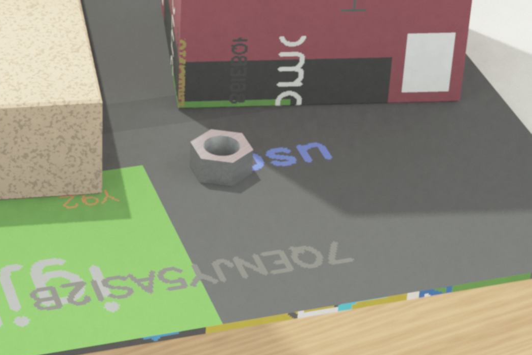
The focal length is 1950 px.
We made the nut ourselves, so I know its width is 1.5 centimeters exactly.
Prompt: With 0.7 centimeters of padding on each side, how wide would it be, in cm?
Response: Going by the figure you gave, it's 2.9 centimeters.

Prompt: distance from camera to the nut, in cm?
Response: The camera is 46.2 centimeters from the nut.

